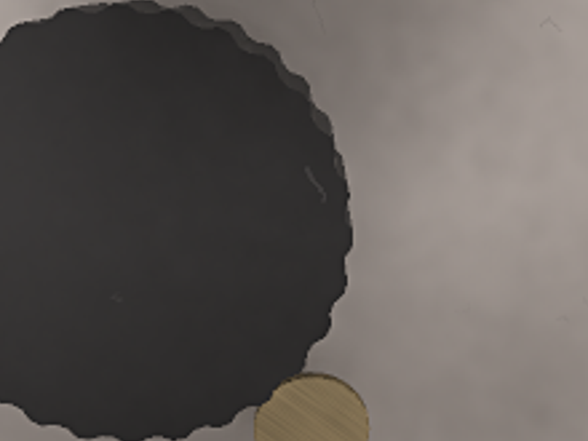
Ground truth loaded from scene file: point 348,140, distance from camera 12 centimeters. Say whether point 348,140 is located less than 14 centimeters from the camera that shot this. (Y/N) Y
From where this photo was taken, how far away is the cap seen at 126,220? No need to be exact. 11 centimeters
